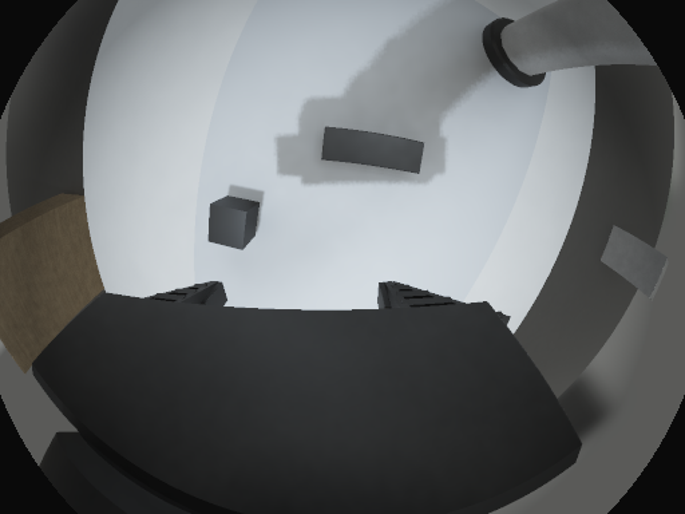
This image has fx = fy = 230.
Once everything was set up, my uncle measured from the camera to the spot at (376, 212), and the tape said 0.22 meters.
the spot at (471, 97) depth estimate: 0.17 meters
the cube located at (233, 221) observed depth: 0.18 meters
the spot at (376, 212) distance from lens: 0.22 meters
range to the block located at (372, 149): 0.17 meters
